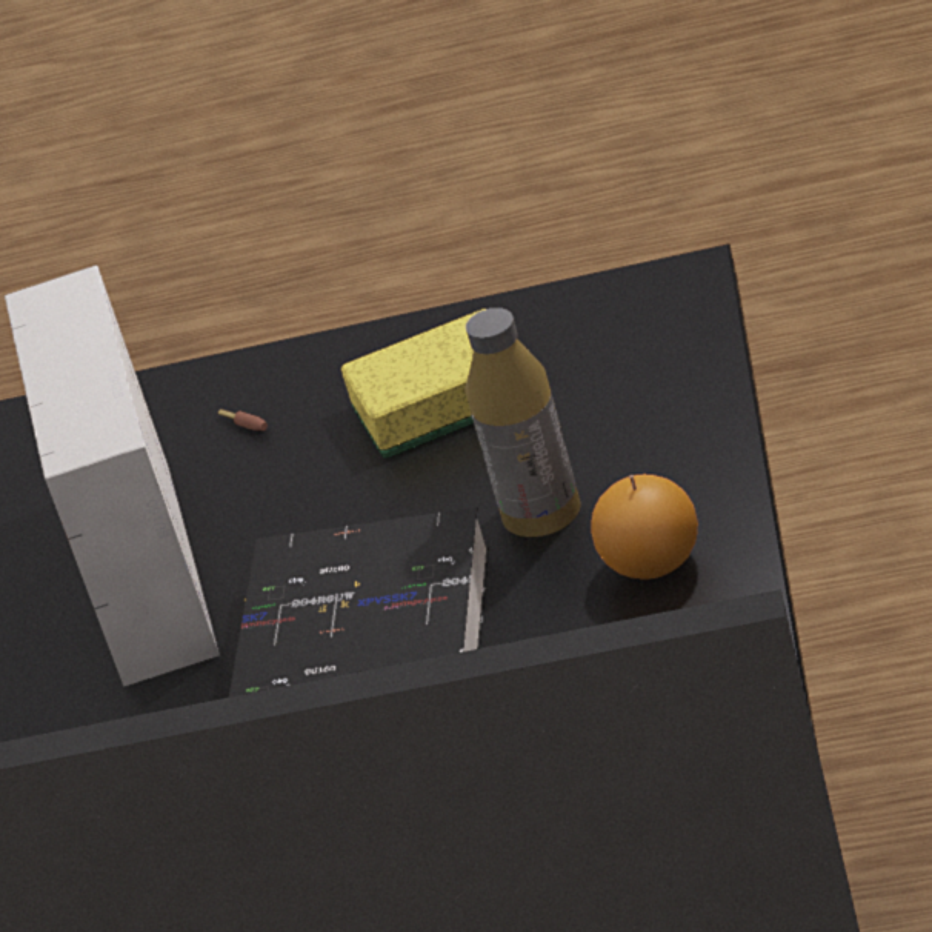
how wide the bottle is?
Approx. 0.05 metres.
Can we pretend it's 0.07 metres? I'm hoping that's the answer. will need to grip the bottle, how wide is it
Approx. 0.05 metres.
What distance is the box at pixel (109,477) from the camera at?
Approx. 2.14 metres.
